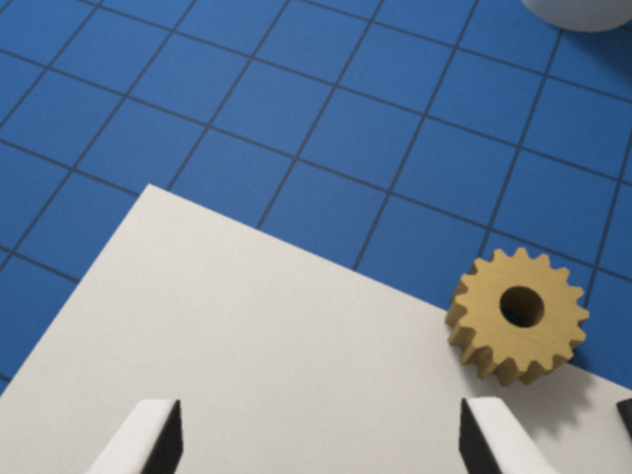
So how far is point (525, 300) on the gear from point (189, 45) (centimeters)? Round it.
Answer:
around 17 cm
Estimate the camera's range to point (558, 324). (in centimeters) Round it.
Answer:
around 17 cm
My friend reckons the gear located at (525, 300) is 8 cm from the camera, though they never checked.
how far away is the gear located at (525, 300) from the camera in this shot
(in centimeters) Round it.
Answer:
around 18 cm
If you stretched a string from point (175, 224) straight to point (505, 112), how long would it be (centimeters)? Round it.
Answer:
around 13 cm
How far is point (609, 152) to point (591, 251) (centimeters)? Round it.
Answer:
around 4 cm
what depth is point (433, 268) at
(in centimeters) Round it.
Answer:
around 21 cm
